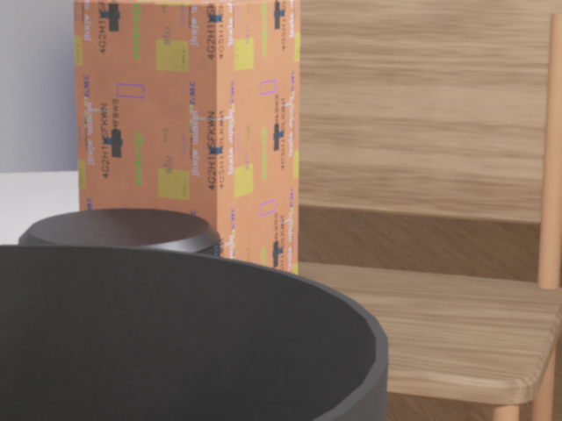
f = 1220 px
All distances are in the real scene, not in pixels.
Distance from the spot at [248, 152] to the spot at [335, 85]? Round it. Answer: Straight line: 119 centimetres.
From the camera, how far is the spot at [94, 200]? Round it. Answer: It's about 51 centimetres away.
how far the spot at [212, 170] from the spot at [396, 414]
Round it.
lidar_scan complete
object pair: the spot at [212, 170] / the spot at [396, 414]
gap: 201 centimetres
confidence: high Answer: It's 201 centimetres.
